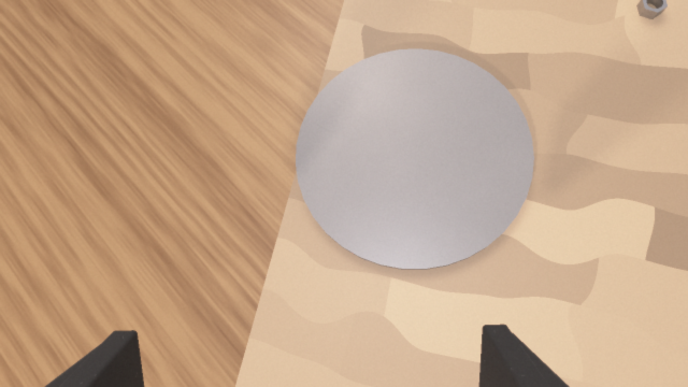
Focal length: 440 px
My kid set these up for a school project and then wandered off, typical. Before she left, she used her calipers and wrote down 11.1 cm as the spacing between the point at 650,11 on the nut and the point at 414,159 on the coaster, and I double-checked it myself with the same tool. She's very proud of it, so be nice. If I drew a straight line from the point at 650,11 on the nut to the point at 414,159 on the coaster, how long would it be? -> 11.1 cm.
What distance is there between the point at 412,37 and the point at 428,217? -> 8 cm.
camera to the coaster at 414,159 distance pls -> 16.7 cm.
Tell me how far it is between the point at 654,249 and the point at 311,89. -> 14.1 cm.
